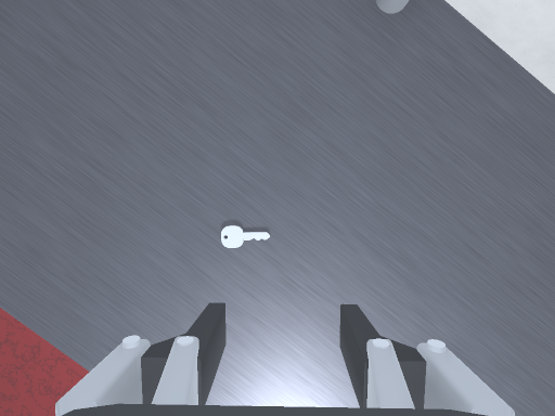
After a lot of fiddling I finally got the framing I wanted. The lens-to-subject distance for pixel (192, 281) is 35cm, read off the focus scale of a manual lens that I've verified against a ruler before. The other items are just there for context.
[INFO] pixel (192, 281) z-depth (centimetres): 35
